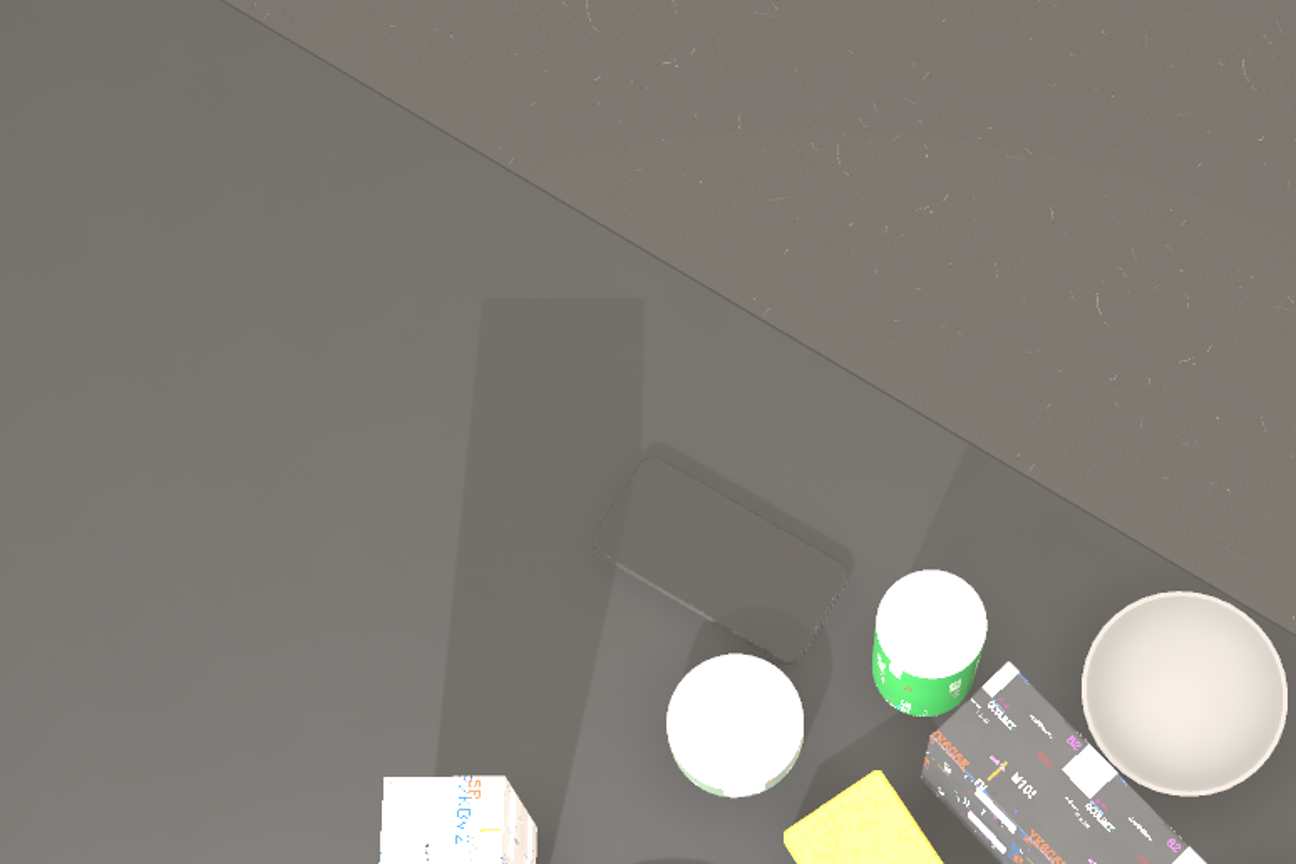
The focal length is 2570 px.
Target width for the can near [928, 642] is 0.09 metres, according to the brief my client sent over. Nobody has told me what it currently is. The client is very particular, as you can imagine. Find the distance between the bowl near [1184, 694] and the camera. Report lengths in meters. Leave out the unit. 1.63
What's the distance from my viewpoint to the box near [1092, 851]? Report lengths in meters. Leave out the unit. 1.46
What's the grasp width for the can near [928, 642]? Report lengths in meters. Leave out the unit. 0.06
